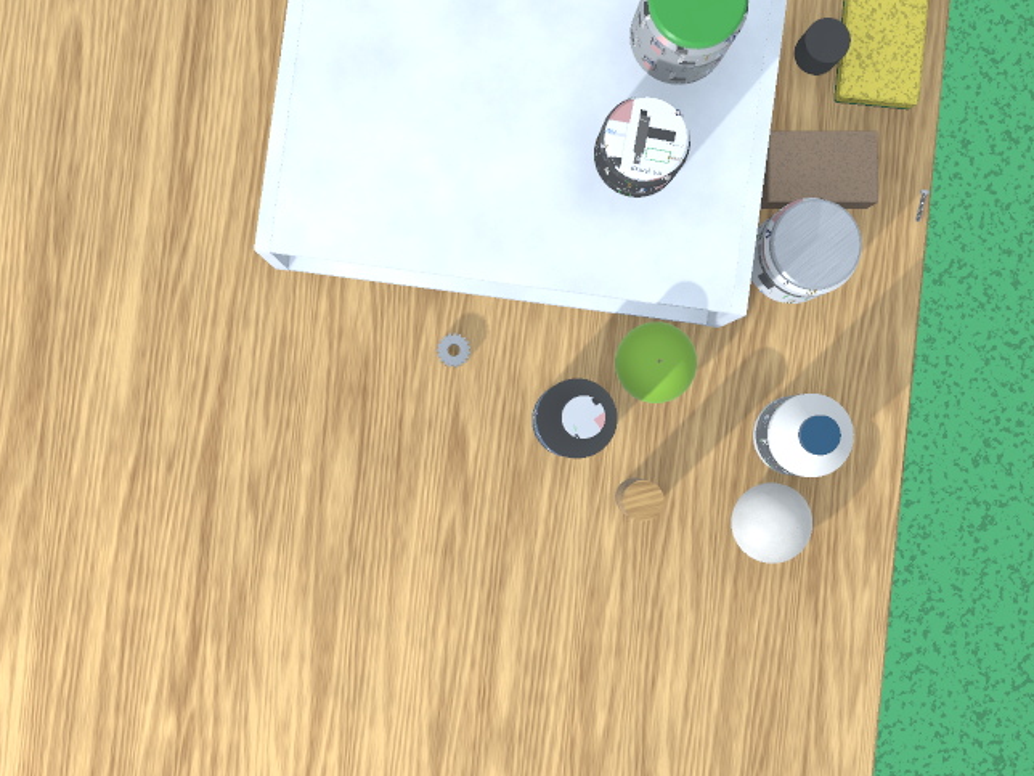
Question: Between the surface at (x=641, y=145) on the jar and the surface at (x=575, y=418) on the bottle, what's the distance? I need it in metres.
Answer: 0.2

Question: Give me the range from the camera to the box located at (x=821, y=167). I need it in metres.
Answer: 1.68

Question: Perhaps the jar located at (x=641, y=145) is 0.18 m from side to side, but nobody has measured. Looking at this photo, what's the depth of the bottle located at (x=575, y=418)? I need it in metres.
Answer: 1.5

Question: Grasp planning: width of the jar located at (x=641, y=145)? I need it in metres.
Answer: 0.06

